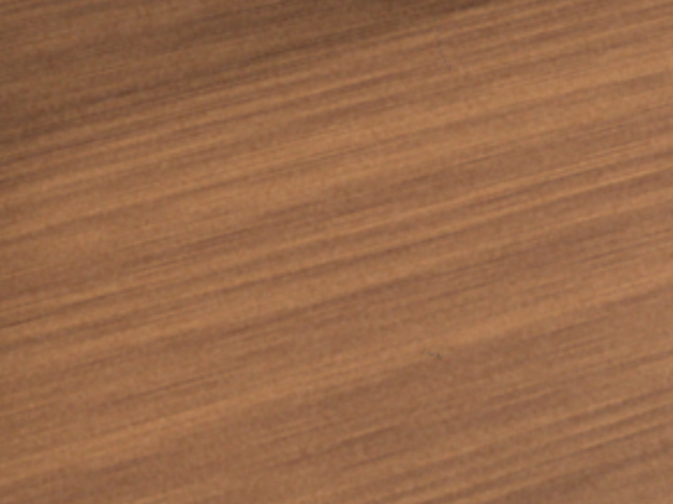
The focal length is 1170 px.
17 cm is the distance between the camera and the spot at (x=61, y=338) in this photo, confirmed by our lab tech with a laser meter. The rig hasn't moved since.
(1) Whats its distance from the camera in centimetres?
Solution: 17 cm
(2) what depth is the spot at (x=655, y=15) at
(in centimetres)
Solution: 20.7 cm
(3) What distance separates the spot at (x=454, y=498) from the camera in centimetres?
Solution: 14.8 cm
